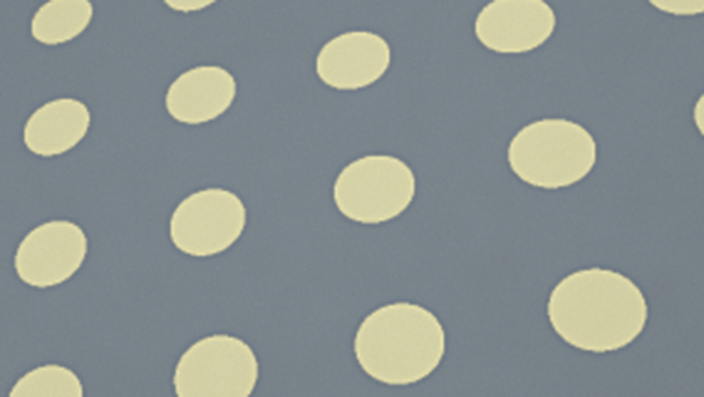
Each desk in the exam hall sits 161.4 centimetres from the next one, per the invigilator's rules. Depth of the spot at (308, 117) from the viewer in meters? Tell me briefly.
That's 0.232m.

